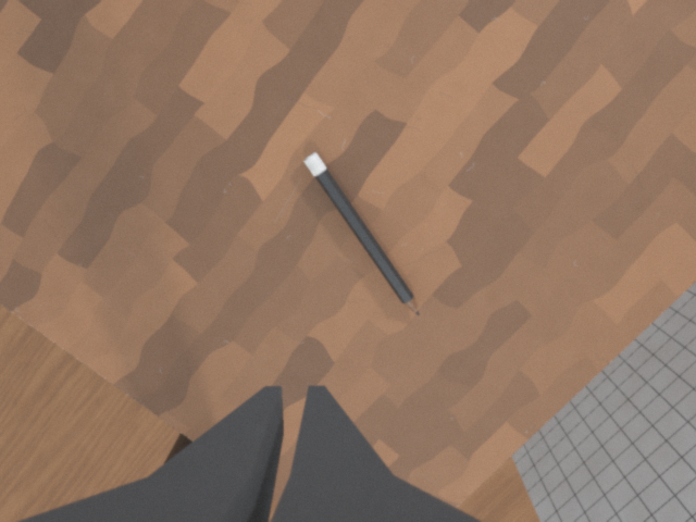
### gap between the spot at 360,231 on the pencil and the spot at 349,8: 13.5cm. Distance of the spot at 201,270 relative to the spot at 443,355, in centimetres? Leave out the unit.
17.7

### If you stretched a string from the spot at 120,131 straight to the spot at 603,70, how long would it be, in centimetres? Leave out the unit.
30.3

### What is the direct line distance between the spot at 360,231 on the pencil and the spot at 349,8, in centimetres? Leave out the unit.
13.5

